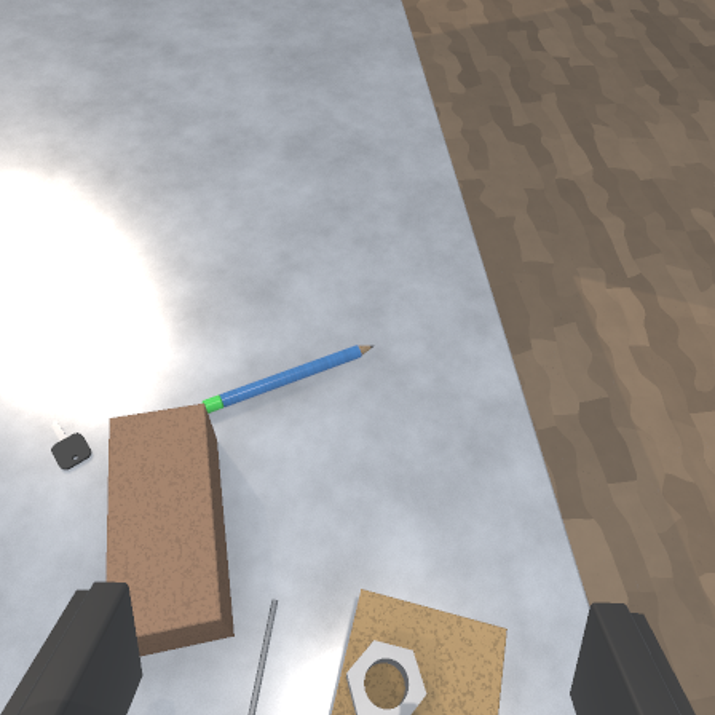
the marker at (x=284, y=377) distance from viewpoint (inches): 19
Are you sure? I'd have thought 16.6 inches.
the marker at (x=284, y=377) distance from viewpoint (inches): 19
